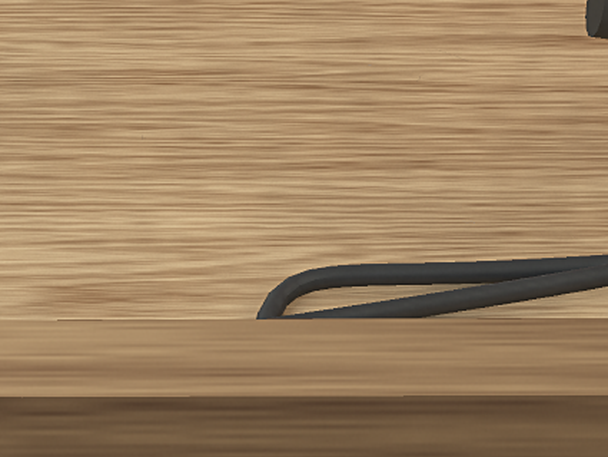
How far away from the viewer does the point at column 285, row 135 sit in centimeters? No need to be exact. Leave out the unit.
138
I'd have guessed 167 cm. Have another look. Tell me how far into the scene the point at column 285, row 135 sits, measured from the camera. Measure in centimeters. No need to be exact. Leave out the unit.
138
